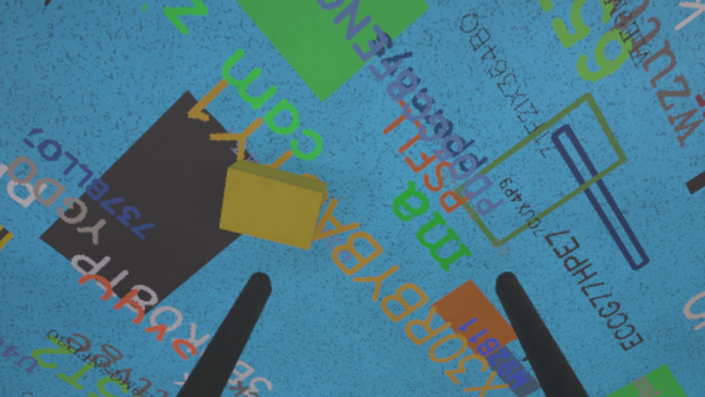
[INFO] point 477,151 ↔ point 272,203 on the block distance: 0.086 m.
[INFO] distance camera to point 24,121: 0.161 m.
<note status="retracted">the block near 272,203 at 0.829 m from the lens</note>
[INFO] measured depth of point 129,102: 0.156 m.
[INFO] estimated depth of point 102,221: 0.174 m.
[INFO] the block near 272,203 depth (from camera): 0.151 m.
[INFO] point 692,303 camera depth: 0.17 m.
